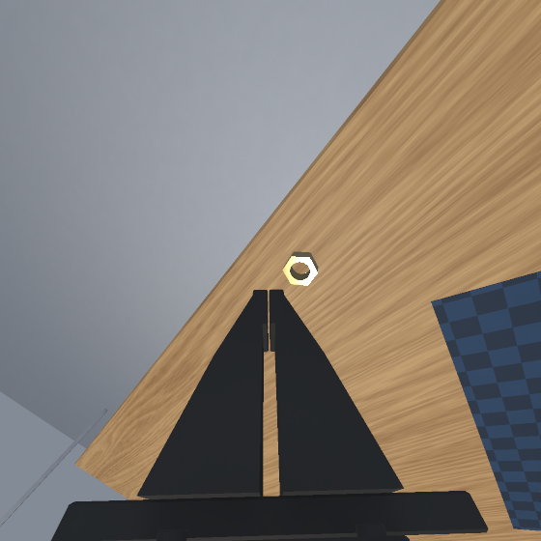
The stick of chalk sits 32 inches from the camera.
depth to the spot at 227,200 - 38.6 inches
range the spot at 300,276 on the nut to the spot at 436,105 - 4.2 inches
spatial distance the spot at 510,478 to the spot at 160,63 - 53.1 inches
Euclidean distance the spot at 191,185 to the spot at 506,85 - 42.3 inches
